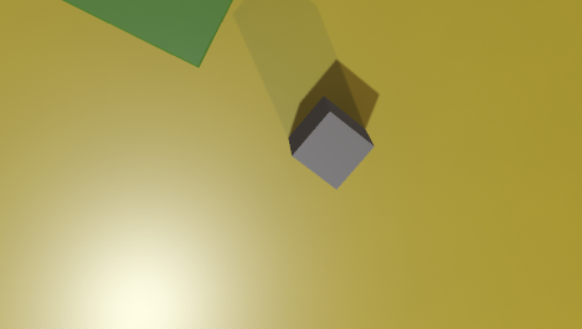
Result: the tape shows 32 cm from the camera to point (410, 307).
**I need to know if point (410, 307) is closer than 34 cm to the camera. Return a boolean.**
true

